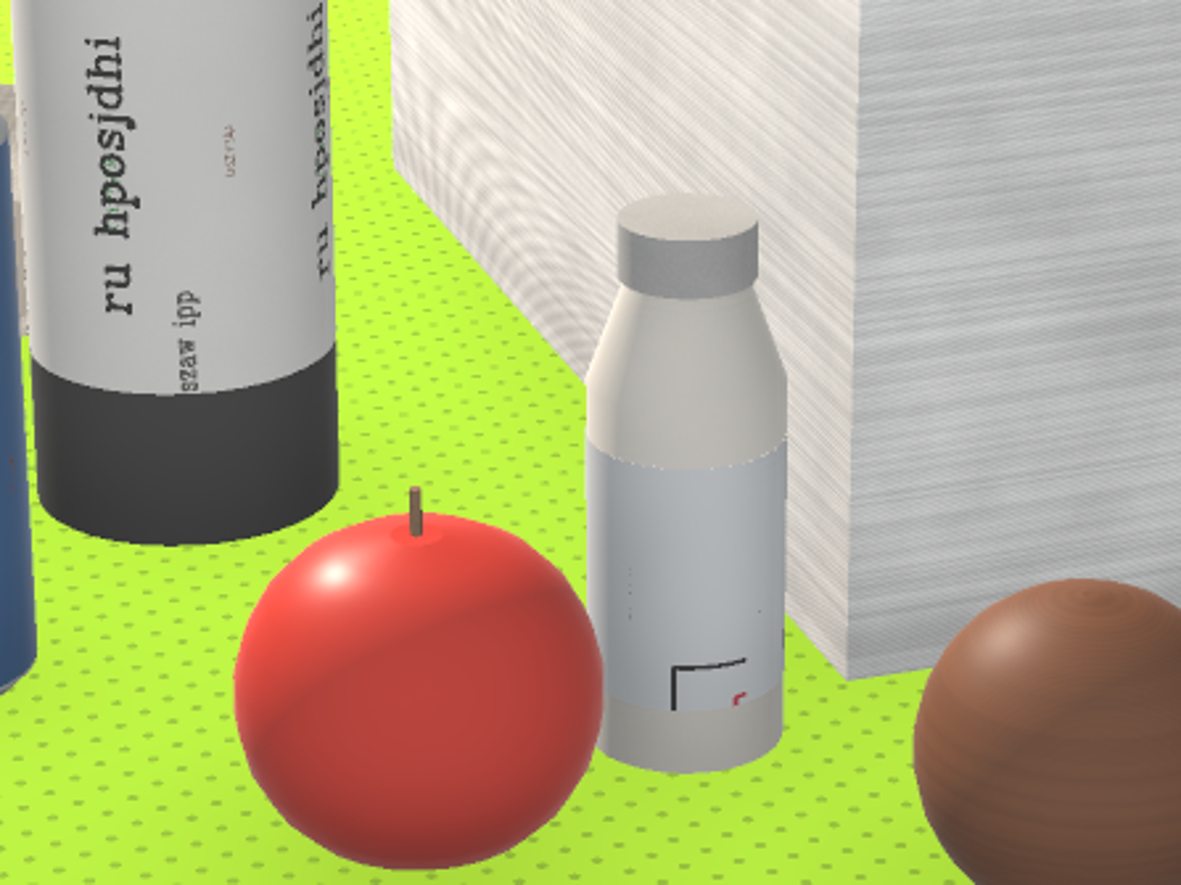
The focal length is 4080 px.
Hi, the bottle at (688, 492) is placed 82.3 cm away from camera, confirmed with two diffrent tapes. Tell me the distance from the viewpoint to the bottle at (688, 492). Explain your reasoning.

Depth = 82.3 cm (as stated)
No estimate is needed, so the answer is 82.3 cm.
